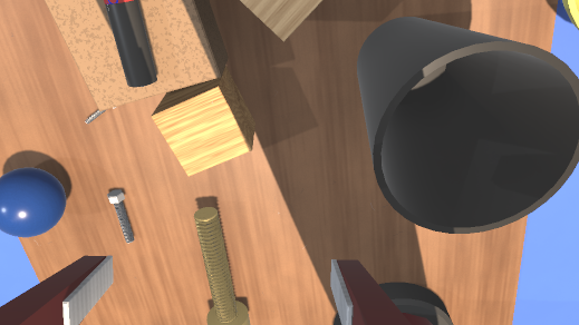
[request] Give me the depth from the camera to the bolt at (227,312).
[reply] 0.324 metres.
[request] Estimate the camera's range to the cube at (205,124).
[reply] 0.238 metres.
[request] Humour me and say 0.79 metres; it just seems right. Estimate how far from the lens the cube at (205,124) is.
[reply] 0.238 metres.
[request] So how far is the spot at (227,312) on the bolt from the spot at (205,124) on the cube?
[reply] 0.153 metres.
